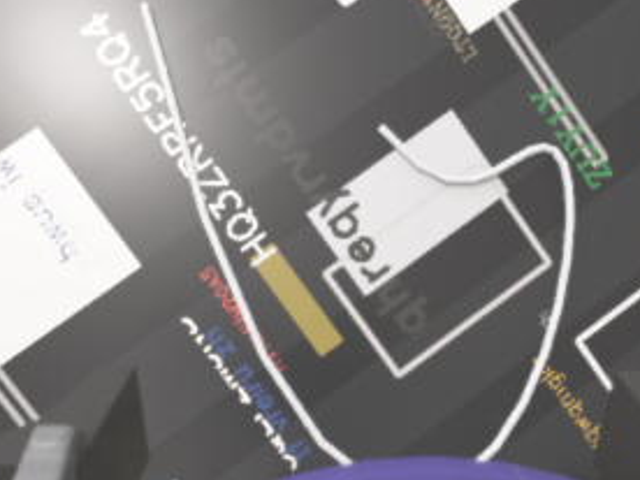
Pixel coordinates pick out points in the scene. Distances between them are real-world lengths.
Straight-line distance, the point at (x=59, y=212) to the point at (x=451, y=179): 15cm.
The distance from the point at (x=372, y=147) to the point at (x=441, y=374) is 9cm.
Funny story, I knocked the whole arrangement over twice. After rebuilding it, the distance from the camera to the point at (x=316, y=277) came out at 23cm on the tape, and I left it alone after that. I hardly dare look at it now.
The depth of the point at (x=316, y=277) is 23cm.
